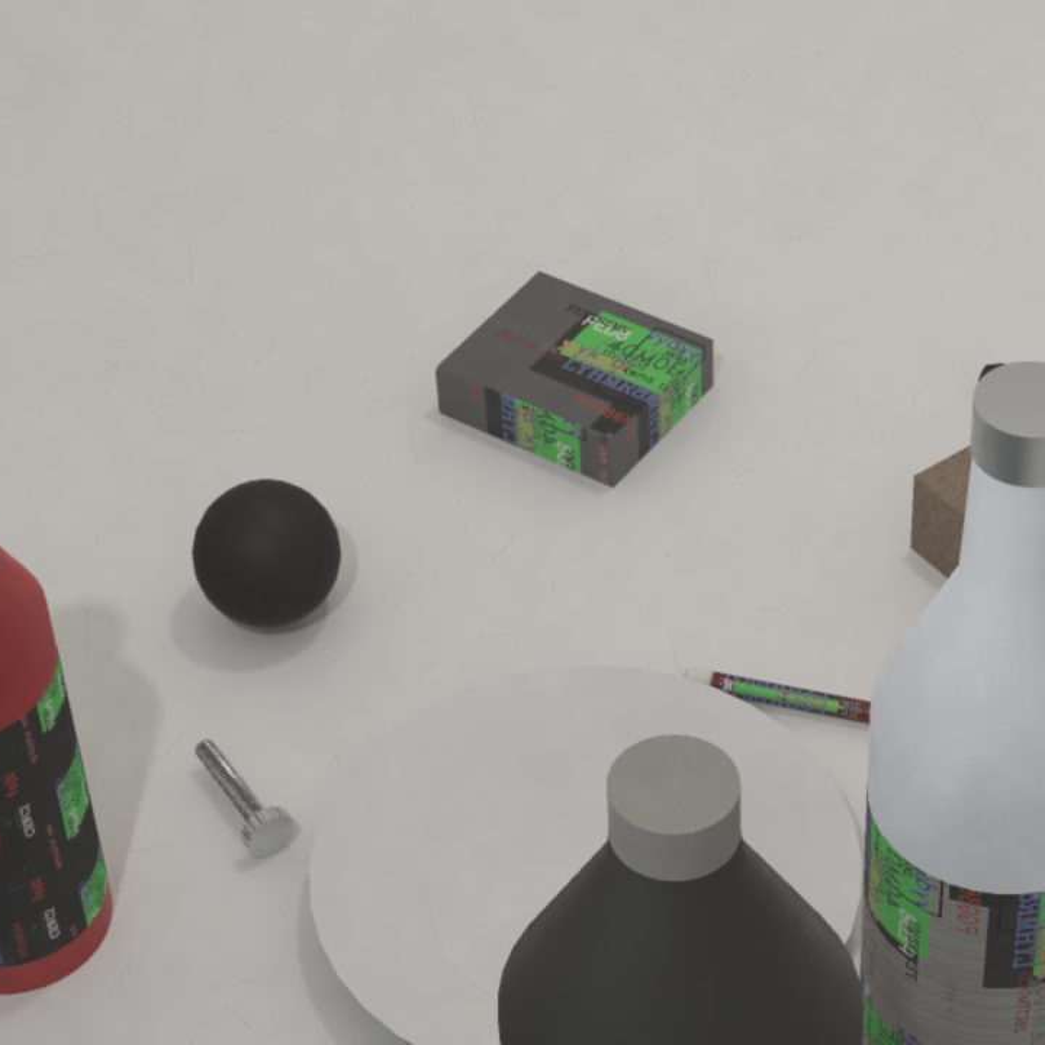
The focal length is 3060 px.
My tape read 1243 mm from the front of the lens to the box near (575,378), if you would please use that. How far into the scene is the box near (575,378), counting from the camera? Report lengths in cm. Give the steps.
Depth ≈ 124.3 cm (your figure)
No estimate is needed, so the answer is 124.3 cm.
